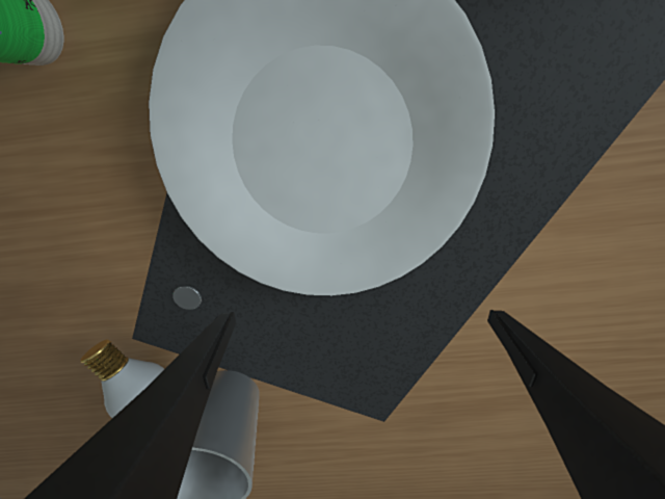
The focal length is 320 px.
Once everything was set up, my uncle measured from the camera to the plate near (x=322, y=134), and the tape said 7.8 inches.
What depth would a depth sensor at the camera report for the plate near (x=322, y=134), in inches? 7.8
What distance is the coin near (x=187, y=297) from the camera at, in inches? 10.1
